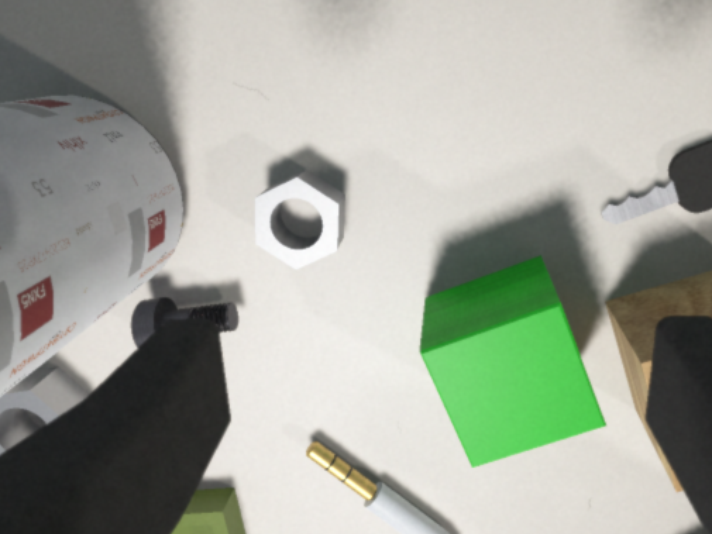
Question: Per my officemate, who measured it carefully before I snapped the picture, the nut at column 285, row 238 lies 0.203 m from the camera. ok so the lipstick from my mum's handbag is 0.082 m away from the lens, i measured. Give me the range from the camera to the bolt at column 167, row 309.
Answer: About 0.218 m.

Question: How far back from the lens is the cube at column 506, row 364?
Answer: About 0.171 m.

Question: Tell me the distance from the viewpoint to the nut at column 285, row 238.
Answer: 0.203 m.

